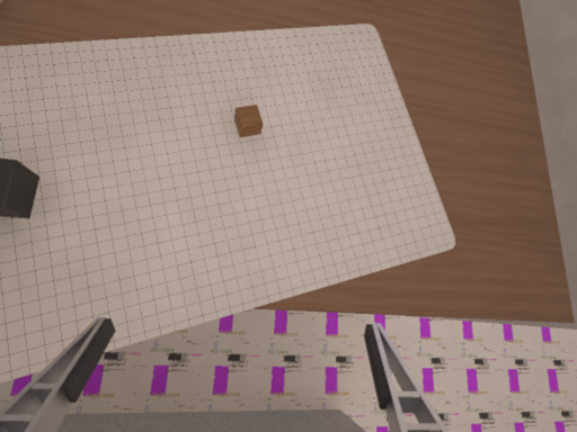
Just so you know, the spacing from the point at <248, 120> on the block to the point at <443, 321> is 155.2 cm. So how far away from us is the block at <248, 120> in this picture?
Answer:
Around 44.7 cm
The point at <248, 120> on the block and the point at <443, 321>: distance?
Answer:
155.2 cm
